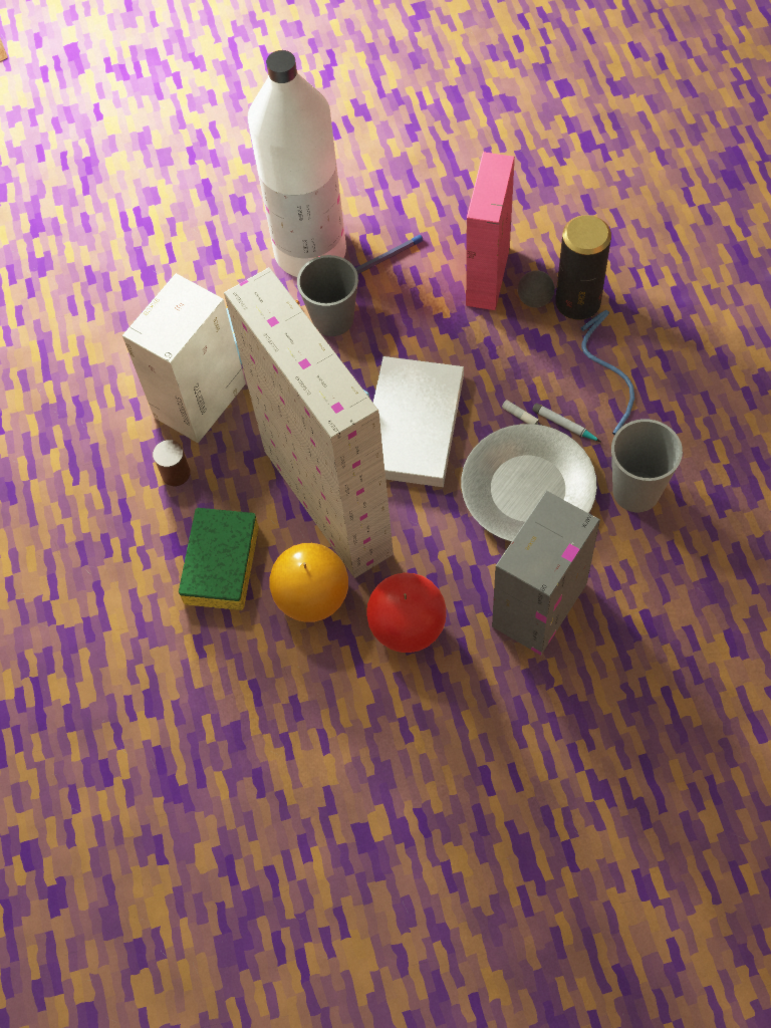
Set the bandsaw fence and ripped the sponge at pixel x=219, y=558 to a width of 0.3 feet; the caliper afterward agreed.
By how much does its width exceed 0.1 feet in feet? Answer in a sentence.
That would be 0.2 feet.

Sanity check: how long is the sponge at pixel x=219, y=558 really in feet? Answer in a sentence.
Along its longest axis, the sponge at pixel x=219, y=558 measures 0.5 feet.

